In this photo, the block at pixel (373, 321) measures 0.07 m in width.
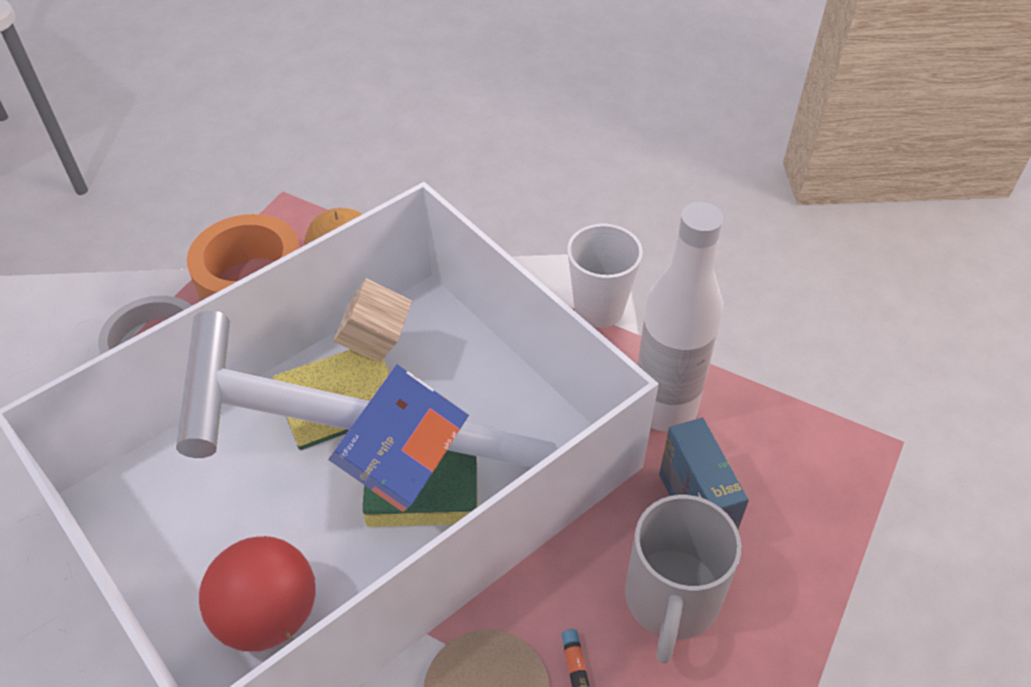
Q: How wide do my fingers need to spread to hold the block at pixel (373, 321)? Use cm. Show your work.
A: Real size = 7.0 cm (from the question)
There's nothing to calculate: the width is 7.0 cm.
